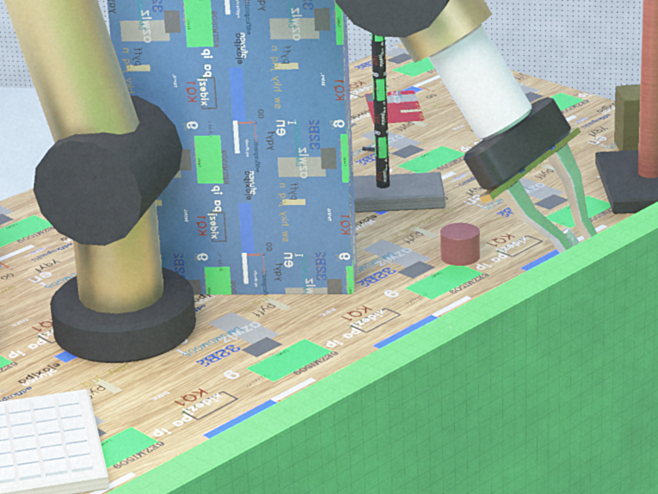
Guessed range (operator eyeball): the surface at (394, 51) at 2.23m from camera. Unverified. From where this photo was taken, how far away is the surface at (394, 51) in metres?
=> 2.25
